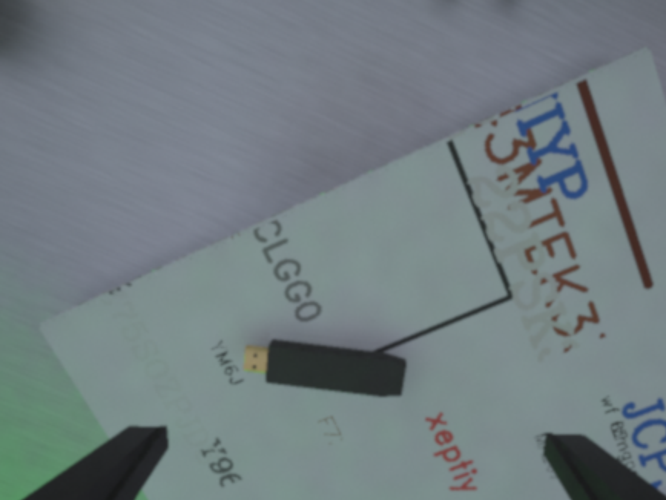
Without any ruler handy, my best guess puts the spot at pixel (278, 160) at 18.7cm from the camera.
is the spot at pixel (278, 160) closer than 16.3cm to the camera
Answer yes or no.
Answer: Yes.
